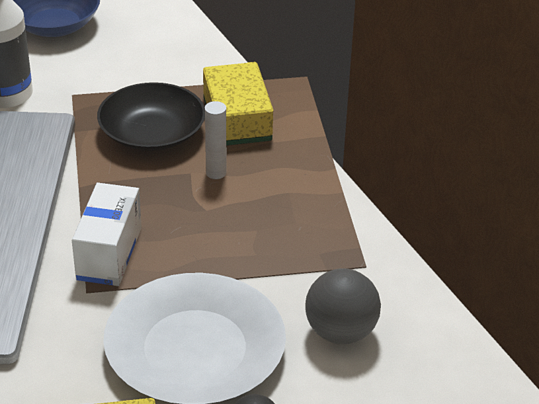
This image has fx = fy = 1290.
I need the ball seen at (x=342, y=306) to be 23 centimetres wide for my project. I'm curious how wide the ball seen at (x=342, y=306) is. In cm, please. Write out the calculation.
Depth ≈ 112.3 cm
Endpoints: (310, 289), (376, 323)
Apparent span = sqrt((376 - 310)^2 + (323 - 289)^2) = 74 px
Physical span = depth * apparent span / focal length = 112.3 * 74 / 1290 = 6.4 cm
